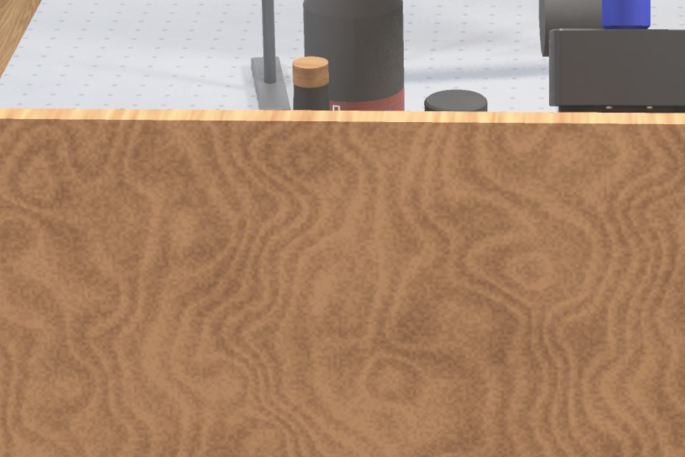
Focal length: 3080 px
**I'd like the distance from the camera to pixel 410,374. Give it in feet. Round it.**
7 feet

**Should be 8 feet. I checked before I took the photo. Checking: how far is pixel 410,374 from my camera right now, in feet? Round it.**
8 feet

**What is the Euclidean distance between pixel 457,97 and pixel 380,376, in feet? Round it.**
3 feet

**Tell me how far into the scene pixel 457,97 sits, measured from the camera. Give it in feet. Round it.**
11 feet

